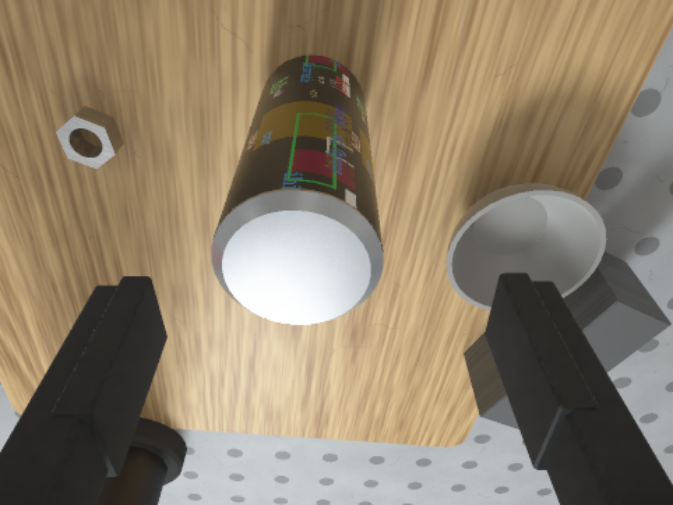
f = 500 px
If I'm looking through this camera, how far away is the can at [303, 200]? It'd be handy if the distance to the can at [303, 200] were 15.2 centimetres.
13.7 centimetres from the camera.

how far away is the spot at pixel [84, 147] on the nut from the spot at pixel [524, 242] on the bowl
Estimated: 25.8 centimetres.

